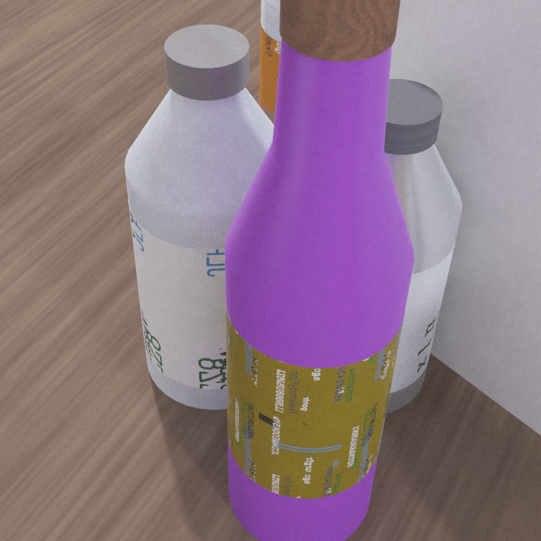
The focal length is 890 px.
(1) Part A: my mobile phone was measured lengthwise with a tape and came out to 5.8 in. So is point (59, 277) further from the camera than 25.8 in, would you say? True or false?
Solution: False
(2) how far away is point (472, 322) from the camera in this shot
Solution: 15.7 in
